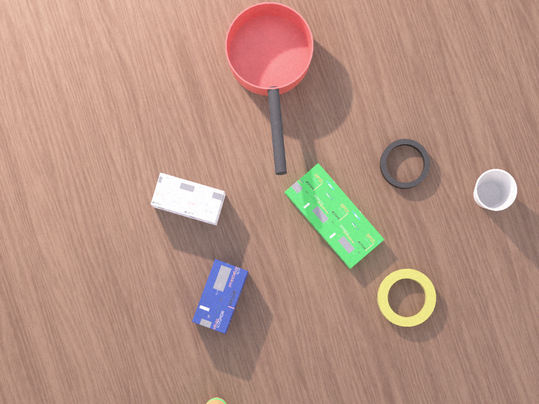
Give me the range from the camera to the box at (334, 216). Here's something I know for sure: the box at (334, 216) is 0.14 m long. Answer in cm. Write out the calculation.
Actual size ≈ 14.0 cm (from the question)
Edge pixels: (301, 178), (367, 254)
Size in the image = √((367 - 301)² + (254 - 178)²) = 101 px
Focal length ≈ 1390 px
Depth = focal length · actual size / size in the image = 1390 · 14.0 / 101 = 192.7 cm
